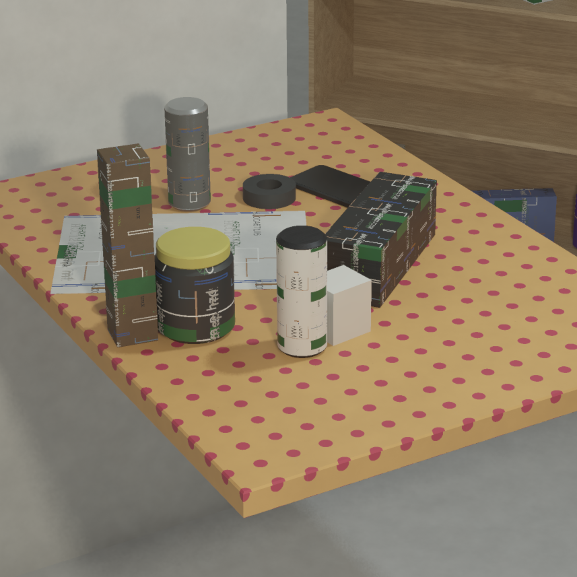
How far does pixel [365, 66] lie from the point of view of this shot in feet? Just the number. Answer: 11.2
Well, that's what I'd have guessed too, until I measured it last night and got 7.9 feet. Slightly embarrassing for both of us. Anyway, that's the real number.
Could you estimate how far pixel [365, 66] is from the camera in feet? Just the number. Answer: 7.9
